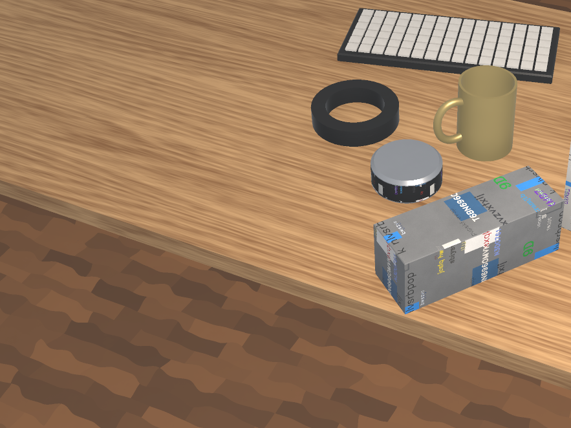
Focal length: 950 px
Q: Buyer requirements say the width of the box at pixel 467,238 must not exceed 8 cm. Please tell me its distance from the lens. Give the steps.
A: Physical size ≈ 9.6 cm
Edge pixels: (452, 195), (487, 279)
Size in pixels = √((487 - 452)² + (279 - 195)²) = 91 px
Depth = focal length · physical size / size in pixels = 950 · 9.6 / 91 = 100.2 cm
